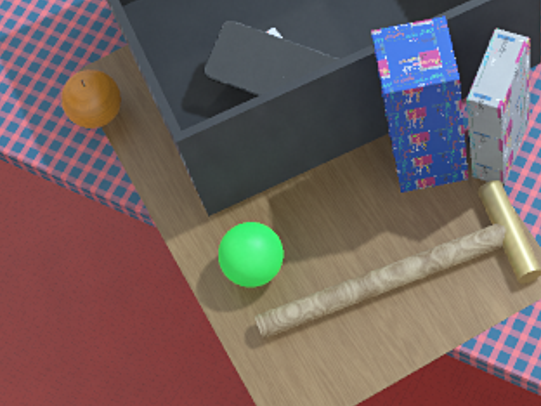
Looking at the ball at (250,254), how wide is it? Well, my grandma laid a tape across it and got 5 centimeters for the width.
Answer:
5 centimeters.
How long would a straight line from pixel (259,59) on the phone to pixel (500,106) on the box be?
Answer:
25 centimeters.
